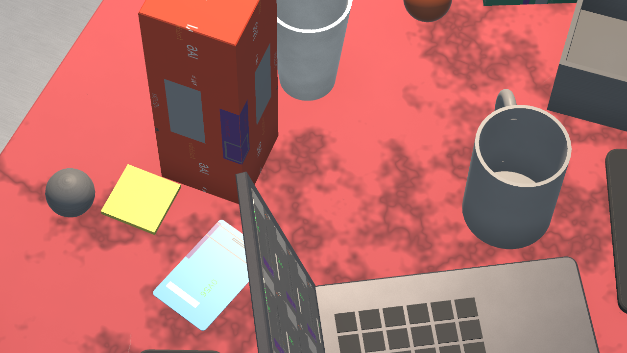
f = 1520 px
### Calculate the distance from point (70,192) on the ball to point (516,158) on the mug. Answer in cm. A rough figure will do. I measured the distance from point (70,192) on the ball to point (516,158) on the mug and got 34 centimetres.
34 centimetres

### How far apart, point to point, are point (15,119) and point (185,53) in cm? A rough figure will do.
about 122 centimetres

